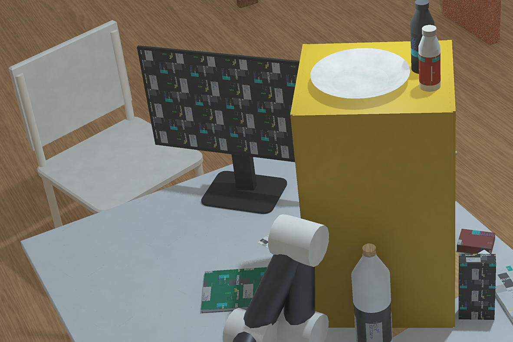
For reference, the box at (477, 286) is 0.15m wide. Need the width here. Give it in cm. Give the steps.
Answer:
Real size ~ 15.0 cm (given)
So the width is 15.0 cm.
